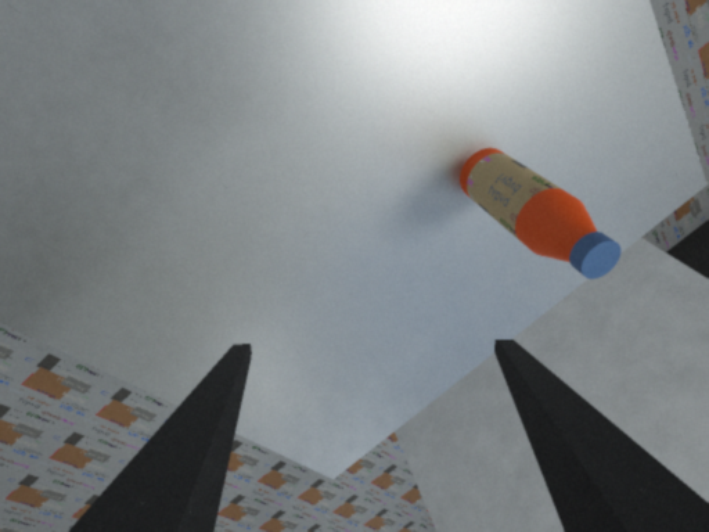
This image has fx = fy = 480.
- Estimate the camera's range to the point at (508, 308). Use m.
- 0.559 meters
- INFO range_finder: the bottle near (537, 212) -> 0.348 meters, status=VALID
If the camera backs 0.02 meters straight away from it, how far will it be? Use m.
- 0.368 meters
